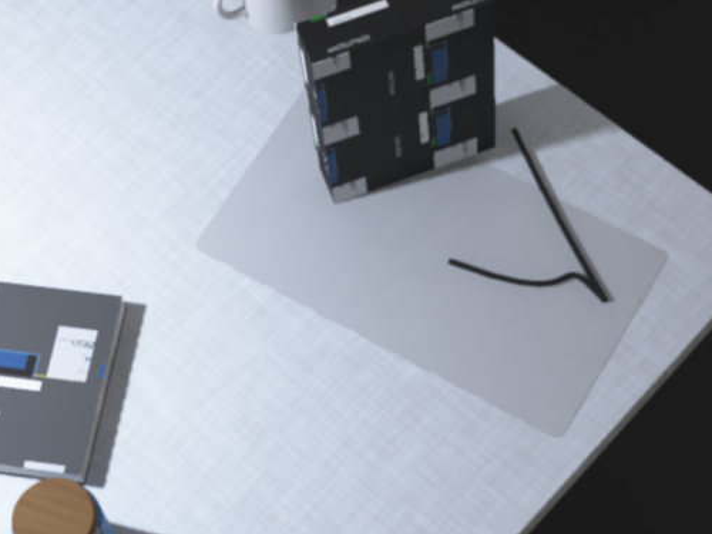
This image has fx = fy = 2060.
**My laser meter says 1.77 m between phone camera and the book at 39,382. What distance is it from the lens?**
The camera sees the book at 39,382 at a depth of 1.77 m.

